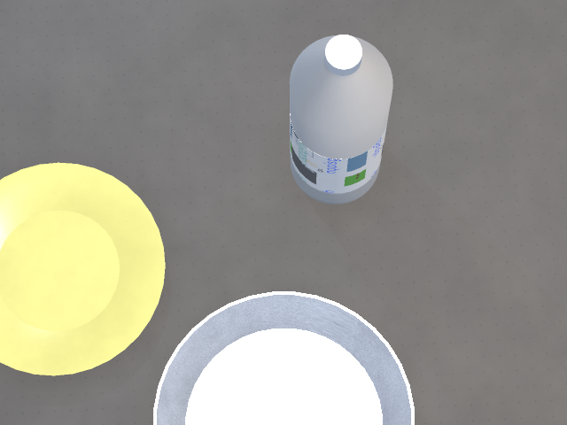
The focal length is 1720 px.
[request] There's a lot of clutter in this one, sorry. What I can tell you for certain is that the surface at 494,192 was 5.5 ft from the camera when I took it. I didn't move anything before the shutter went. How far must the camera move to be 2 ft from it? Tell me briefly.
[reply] Going by the figure you gave, it's 3.5 ft.
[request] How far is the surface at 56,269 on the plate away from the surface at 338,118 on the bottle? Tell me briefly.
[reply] Straight line: 1.2 ft.
